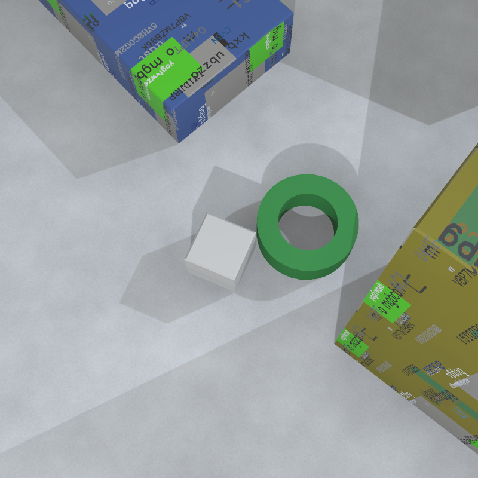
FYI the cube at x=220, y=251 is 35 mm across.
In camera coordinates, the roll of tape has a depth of 458 mm.
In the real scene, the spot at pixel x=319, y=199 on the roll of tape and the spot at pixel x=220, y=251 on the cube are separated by 75 mm, point to point.
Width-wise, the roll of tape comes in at 63 mm.
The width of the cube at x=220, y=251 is 35 mm.
